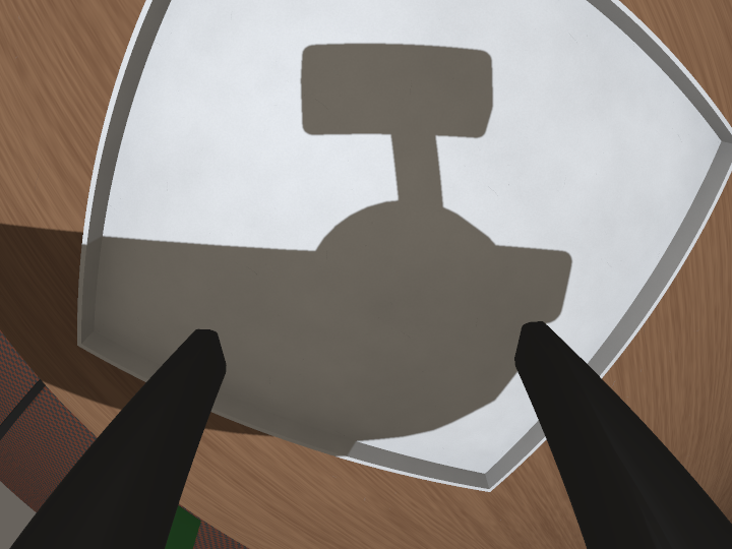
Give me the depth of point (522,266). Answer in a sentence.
Measured from the camera, point (522,266) is 17.3 centimetres away.
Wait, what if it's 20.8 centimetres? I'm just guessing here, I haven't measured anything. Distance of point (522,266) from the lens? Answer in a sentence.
Along the camera's viewing axis, point (522,266) is 17.3 centimetres out.
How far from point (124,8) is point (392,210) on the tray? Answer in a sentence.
A string stretched from point (392,210) on the tray to point (124,8) would measure 16.2 centimetres.
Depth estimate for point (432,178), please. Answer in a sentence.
The camera depth at point (432,178) is 15.6 centimetres.
